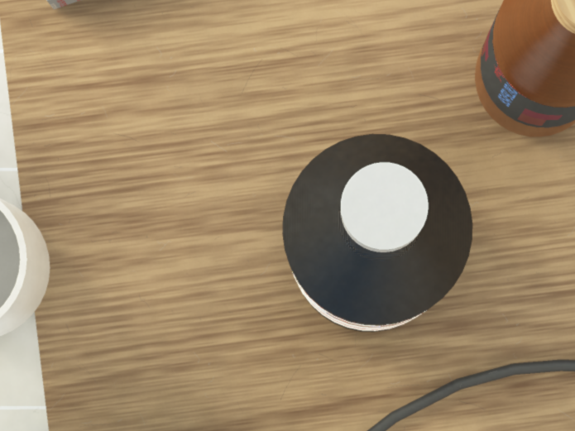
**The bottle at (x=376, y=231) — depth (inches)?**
27.9 inches

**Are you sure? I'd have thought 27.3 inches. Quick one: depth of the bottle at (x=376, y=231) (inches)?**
27.9 inches

